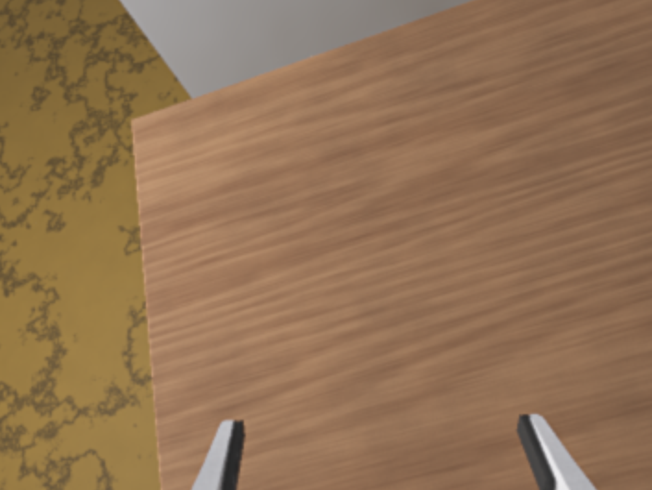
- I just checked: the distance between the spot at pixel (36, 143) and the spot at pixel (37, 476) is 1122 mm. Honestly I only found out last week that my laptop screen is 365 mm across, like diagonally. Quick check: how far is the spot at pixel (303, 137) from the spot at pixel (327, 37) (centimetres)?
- Around 36.3 cm.
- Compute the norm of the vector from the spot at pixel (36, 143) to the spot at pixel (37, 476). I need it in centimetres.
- 112.2 cm.
